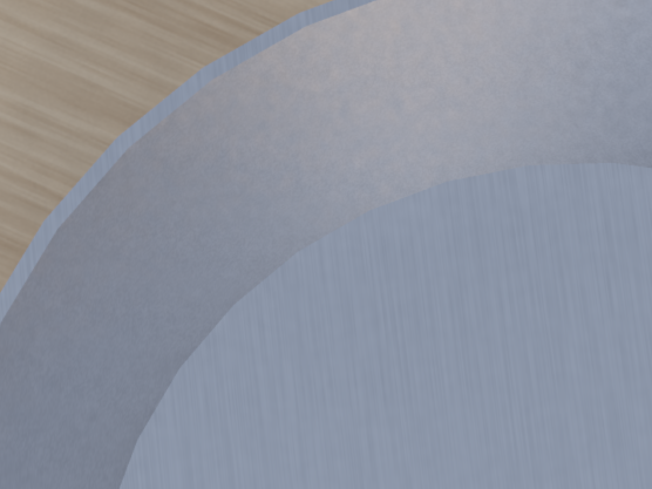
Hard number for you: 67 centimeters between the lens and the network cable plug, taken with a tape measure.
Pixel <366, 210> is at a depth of 86 centimeters.
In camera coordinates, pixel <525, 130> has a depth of 86 centimeters.
